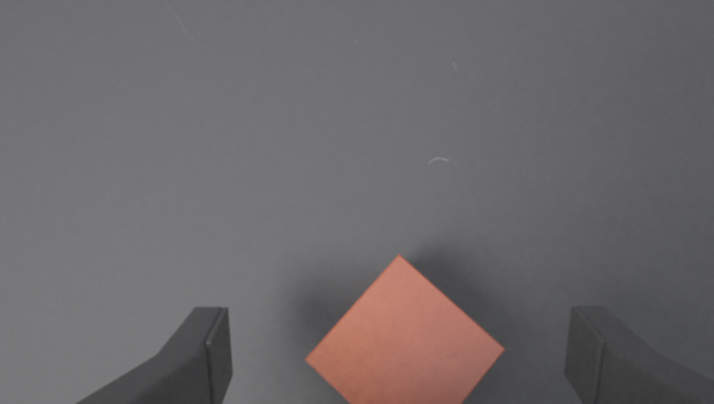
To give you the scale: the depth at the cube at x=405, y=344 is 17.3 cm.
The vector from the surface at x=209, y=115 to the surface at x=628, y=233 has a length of 18.2 cm.
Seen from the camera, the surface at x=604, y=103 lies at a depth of 24.6 cm.
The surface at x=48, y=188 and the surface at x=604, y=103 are 23.8 cm apart.
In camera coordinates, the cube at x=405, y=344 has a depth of 17.3 cm.
